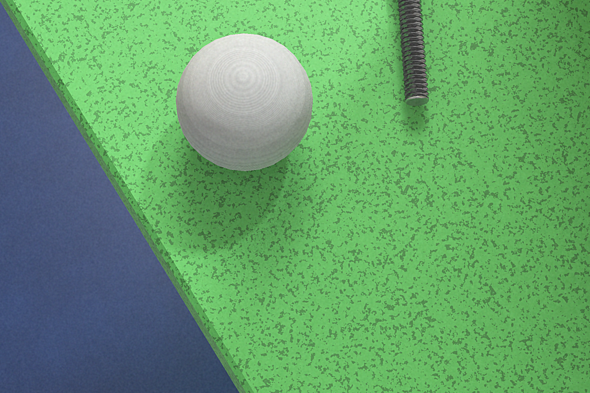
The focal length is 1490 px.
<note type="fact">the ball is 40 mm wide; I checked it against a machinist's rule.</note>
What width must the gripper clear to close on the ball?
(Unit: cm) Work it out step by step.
Physical size ≈ 4.0 cm (given)
Answer: 4.0 cm
